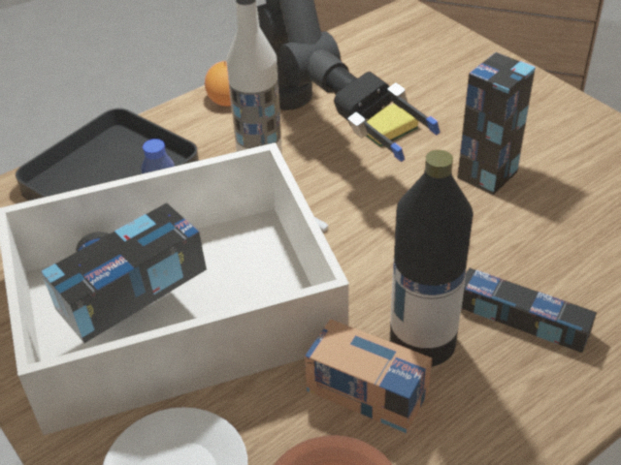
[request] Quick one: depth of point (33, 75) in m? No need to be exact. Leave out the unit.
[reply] 3.36
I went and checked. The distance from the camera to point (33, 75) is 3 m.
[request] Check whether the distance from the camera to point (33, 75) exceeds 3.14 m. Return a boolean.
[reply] False
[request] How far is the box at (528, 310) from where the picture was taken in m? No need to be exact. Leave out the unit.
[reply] 1.03
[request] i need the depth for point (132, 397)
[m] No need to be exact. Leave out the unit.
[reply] 0.98
